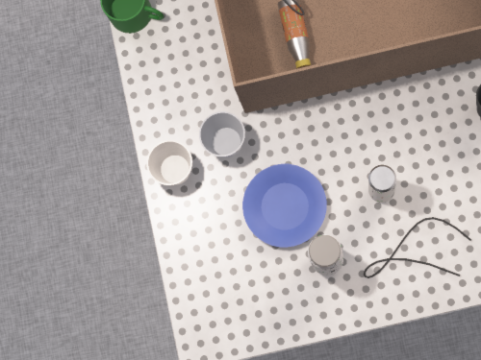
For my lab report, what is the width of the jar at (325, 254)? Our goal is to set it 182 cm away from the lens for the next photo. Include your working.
Depth: about 230.5 cm
Opposite edges: (308, 255), (342, 255)
Span in pixels = 342 - 308 = 34 px
Focal length: about 1240 px
True span = depth * span in pixels / focal length = 230.5 * 34 / 1240 = 6.3 cm
